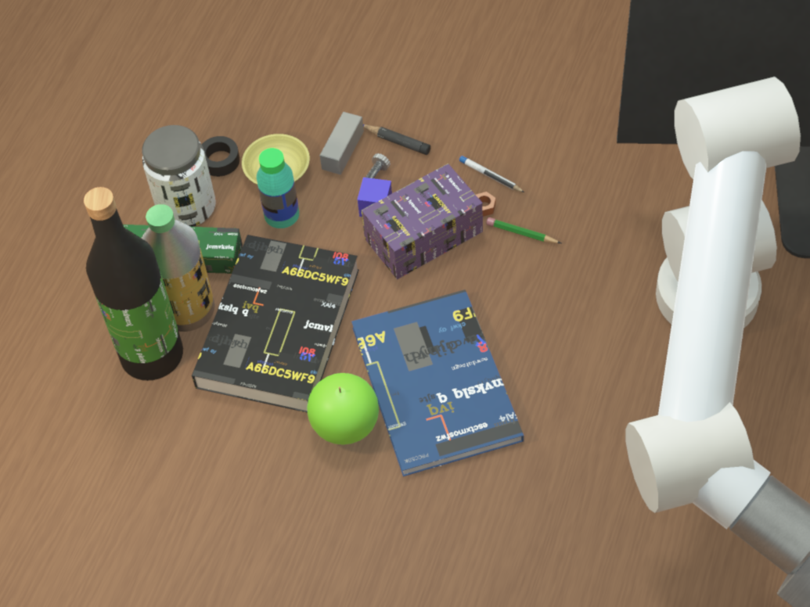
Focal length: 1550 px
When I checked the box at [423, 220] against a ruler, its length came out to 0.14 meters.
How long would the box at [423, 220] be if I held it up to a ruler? 0.14 meters
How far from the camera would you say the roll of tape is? 2.01 meters
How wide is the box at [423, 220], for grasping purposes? 0.09 meters
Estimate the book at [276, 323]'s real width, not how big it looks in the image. 0.15 meters
